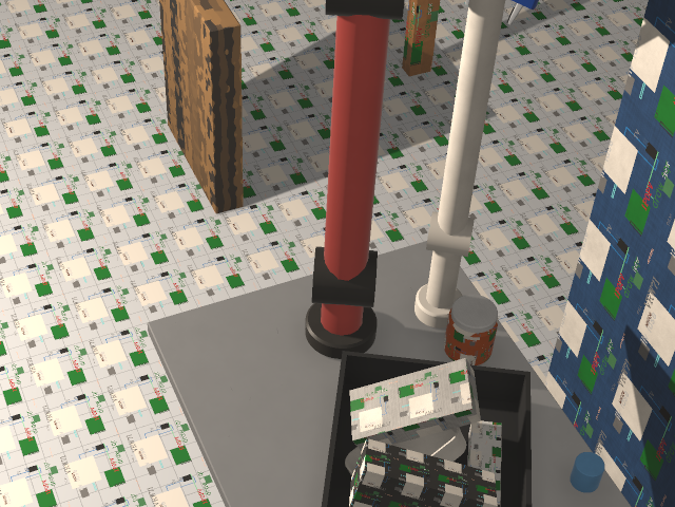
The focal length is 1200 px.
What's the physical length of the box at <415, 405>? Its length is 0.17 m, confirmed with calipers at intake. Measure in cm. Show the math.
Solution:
Physical span = 17.0 cm (given)
No estimate is needed, so the answer is 17.0 cm.
